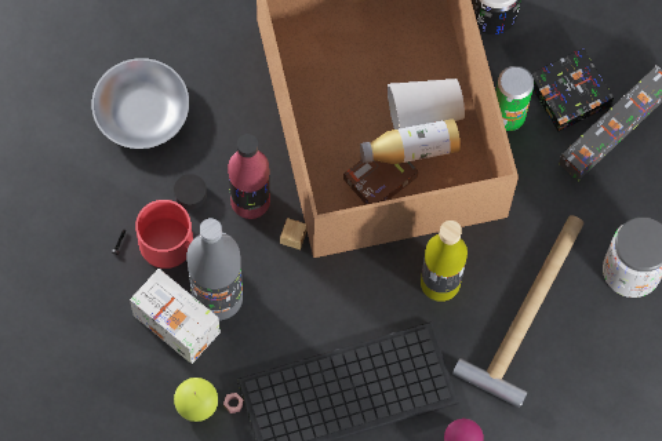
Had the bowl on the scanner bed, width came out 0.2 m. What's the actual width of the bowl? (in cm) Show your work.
True size ≈ 20.0 cm (your figure)
So the width is 20.0 cm.
